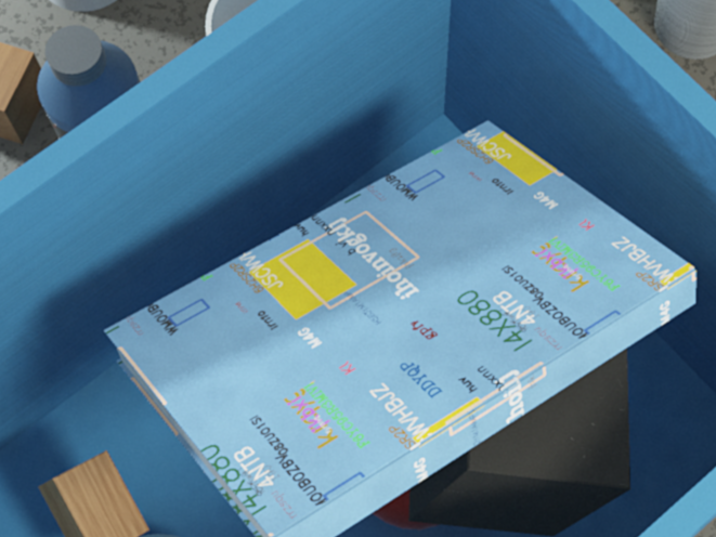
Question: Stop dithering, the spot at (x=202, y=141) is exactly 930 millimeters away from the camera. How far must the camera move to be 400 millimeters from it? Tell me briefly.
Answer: That comes to 530 millimeters.

